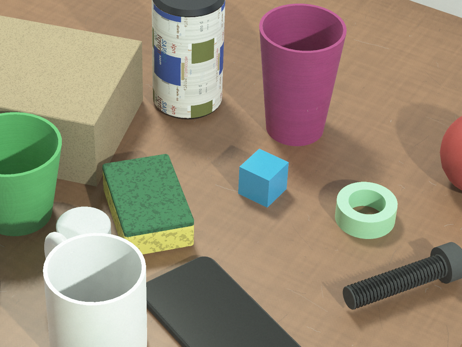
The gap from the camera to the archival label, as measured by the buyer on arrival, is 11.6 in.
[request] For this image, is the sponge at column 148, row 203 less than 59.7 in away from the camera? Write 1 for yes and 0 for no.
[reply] 1
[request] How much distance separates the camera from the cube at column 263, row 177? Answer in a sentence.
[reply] It's roughly 43.1 in from the lens.
